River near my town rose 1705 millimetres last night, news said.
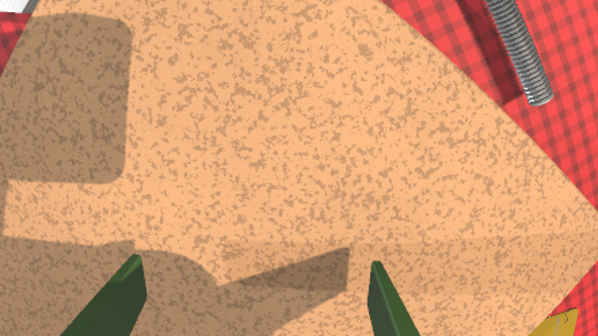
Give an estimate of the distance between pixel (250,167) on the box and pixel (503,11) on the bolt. 92 millimetres
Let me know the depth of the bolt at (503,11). It's roughly 118 millimetres from the lens.
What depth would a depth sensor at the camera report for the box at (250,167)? Close to 125 millimetres.
